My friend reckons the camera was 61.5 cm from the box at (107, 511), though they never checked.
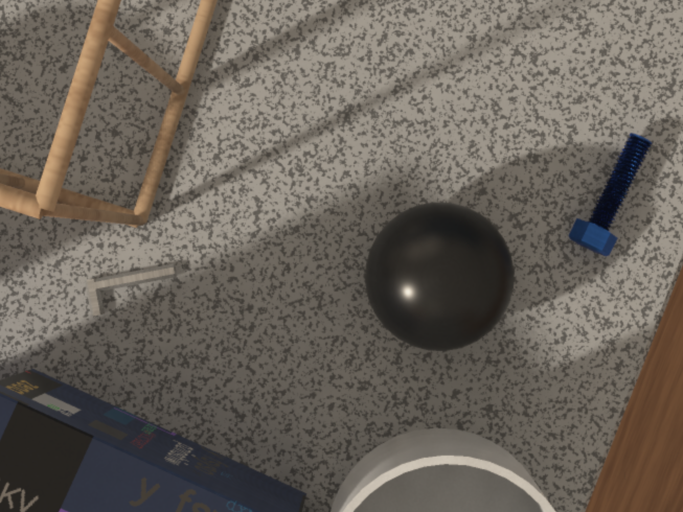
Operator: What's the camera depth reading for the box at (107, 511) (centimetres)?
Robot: ~53.6 cm
